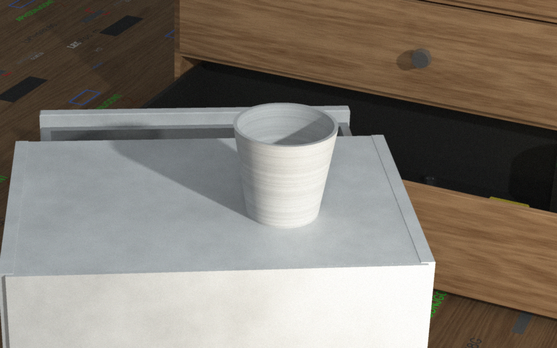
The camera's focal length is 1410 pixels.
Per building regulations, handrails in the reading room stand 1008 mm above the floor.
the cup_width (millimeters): 70
